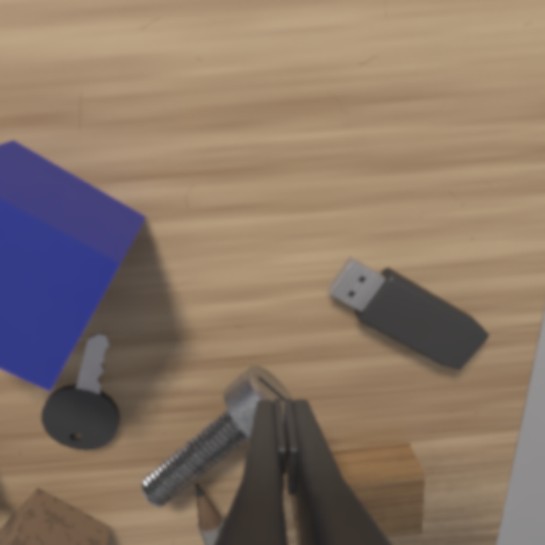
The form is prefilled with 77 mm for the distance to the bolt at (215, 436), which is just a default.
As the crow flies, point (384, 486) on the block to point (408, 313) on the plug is 61 mm.
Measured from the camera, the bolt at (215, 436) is 155 mm away.
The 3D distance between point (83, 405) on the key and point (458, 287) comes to 126 mm.
